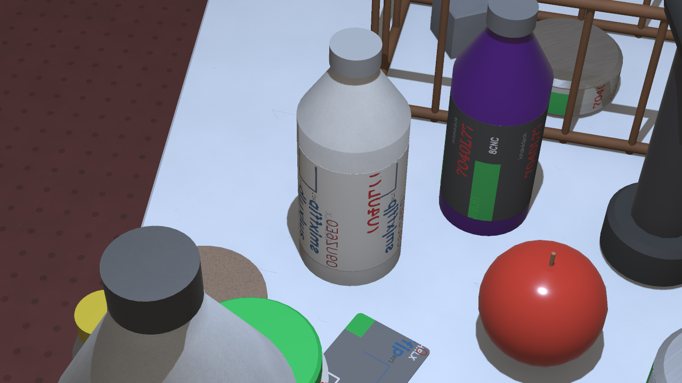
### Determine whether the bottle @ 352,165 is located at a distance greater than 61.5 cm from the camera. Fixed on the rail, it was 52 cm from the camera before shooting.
no

